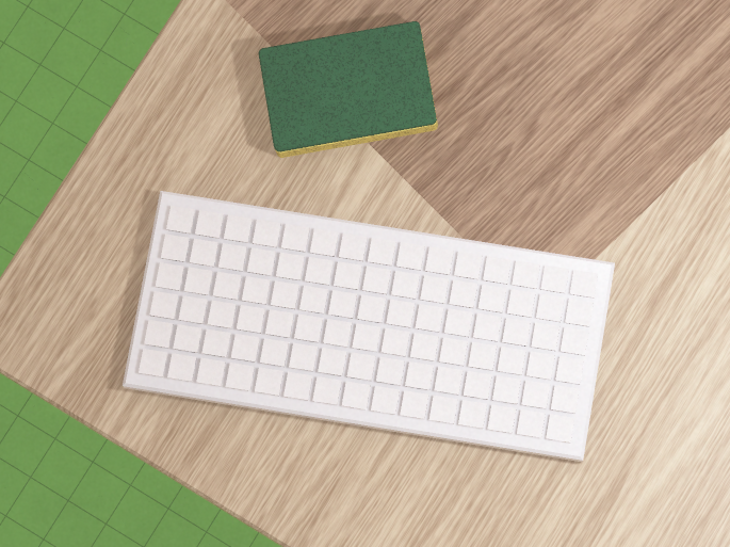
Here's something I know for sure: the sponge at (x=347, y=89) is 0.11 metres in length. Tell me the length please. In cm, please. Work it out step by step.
True size = 11.0 cm (your figure)
So the length is 11.0 cm.
